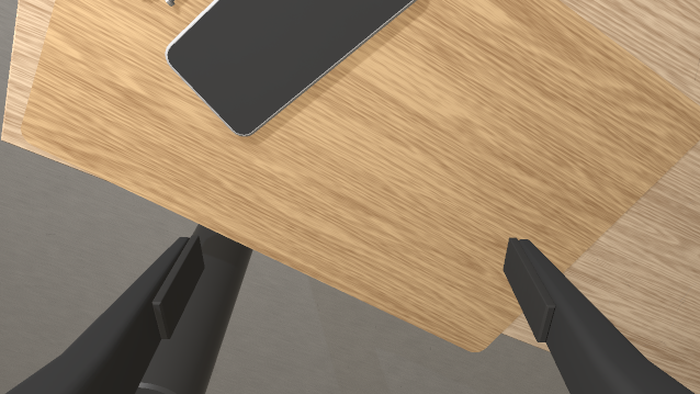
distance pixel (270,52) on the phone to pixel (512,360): 164.5 centimetres
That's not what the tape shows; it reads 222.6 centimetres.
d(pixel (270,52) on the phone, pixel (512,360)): 222.6 centimetres
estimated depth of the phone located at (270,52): 37.7 centimetres
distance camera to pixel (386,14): 36.3 centimetres
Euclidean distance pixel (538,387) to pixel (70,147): 245.7 centimetres
